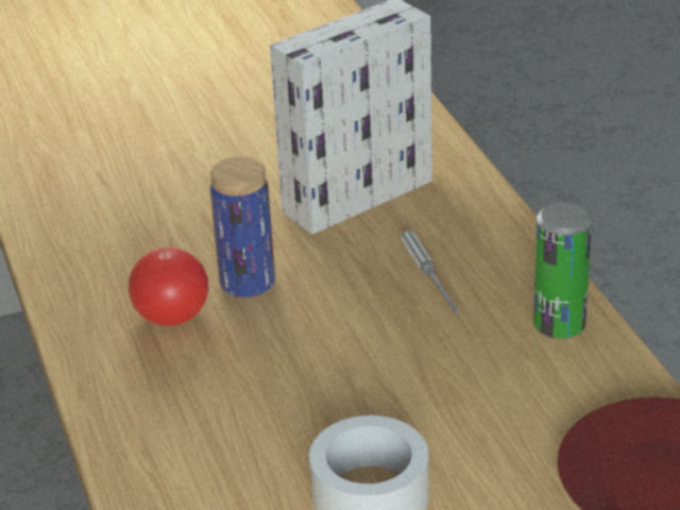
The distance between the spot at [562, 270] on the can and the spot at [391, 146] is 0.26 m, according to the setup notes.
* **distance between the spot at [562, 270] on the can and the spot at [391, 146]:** 0.26 m
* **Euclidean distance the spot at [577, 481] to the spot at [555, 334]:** 0.18 m
